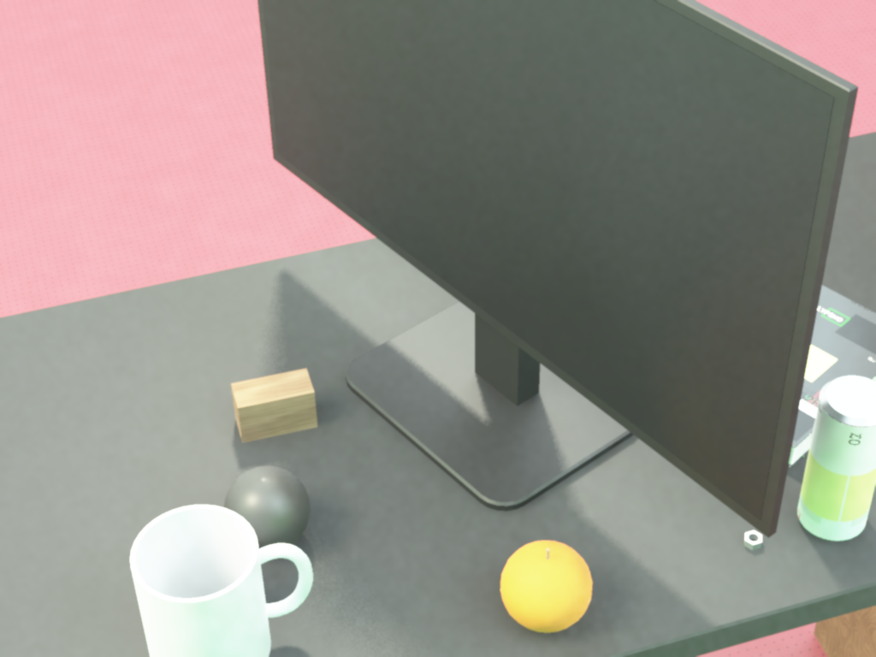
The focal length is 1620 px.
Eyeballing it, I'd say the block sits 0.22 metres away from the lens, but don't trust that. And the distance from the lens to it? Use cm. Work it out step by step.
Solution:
True span ≈ 6.6 cm
Endpoints: (235, 413), (314, 396)
Span in pixels = √((314 − 235)² + (413 − 396)²) = 81 px
Distance from the camera = focal length × true span ÷ span in pixels = 1620 × 6.6 ÷ 81 = 132.0 cm
